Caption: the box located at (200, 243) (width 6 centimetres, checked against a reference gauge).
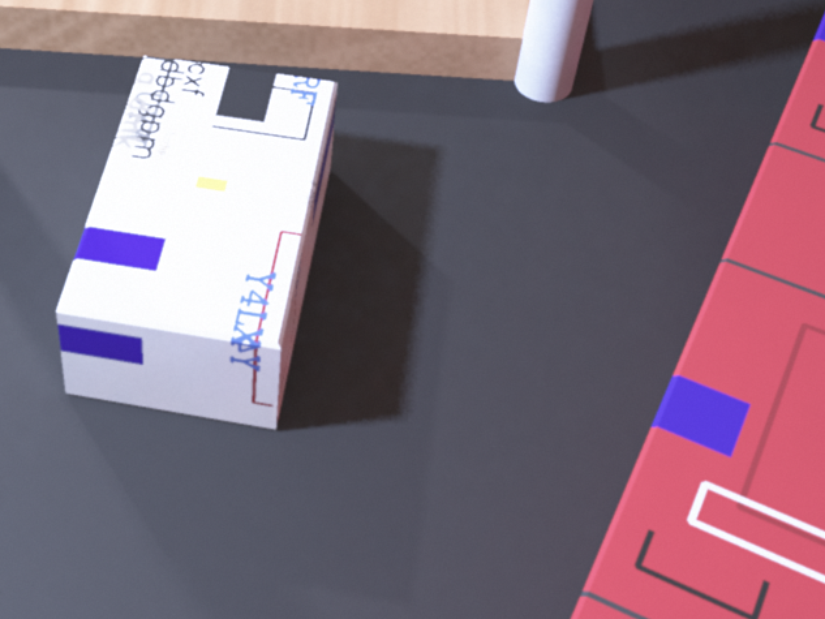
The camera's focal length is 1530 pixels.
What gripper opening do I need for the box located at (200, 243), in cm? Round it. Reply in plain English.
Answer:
6 centimetres wide.
